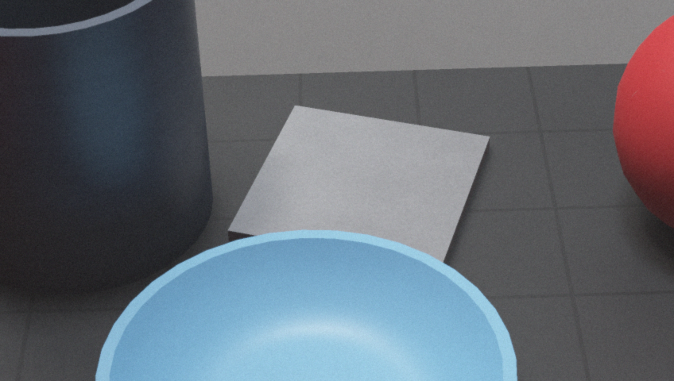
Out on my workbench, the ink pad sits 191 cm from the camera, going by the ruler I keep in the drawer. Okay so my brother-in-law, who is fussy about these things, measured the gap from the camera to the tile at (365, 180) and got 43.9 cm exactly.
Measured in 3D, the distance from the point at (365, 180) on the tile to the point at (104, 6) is 8.5 cm.
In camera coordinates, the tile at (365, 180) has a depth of 43.9 cm.
